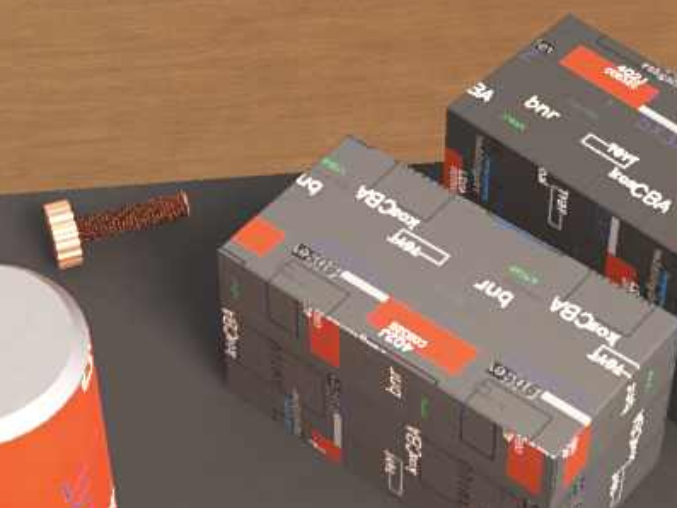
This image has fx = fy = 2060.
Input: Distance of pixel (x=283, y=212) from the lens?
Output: 26.2 inches
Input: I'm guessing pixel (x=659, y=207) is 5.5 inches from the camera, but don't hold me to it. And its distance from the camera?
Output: 25.9 inches
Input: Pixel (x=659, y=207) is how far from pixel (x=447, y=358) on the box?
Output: 3.5 inches
